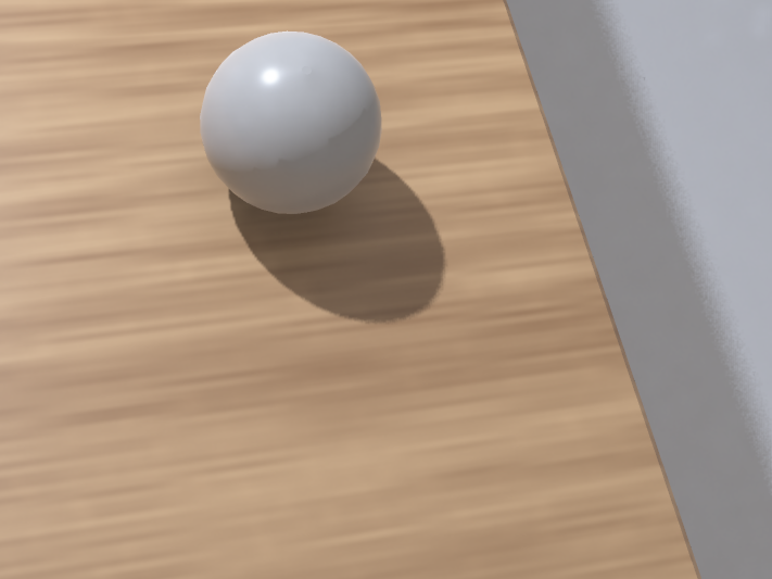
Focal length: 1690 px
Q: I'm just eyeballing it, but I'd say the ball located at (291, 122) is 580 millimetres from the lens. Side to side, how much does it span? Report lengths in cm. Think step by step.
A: Depth: about 38.9 cm
Opposite edges: (226, 58), (354, 186)
Size in the image = sqrt((354 - 226)^2 + (186 - 58)^2) = 181 px
Actual size = depth * size in the image / focal length = 38.9 * 181 / 1690 = 4.2 cm
